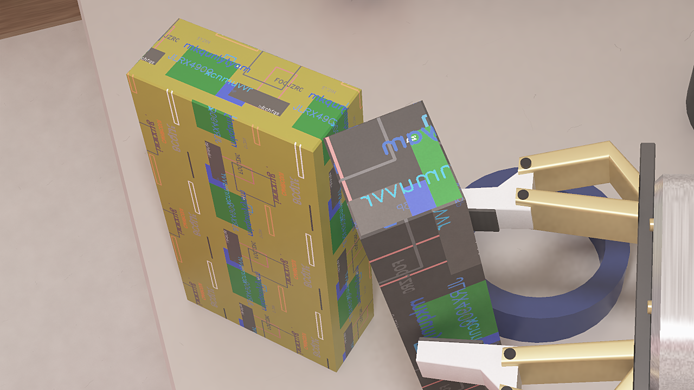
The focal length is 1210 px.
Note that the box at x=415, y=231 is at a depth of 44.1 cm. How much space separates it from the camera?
The distance from the camera to the box at x=415, y=231 is 44.1 cm.
